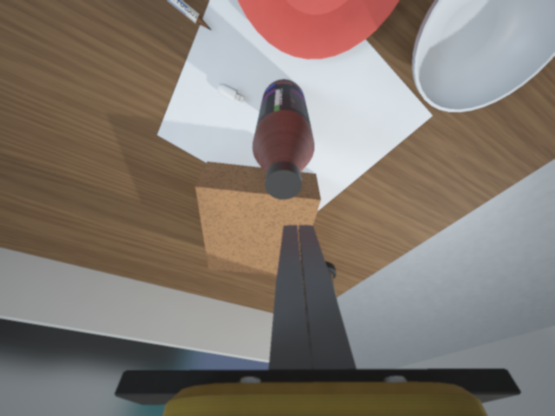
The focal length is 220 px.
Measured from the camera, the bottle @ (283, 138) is 20 cm away.
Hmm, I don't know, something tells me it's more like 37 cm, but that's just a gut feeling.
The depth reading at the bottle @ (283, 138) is 20 cm.
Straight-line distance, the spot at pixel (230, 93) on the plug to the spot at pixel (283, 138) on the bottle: 17 cm.
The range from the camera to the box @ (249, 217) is 39 cm.
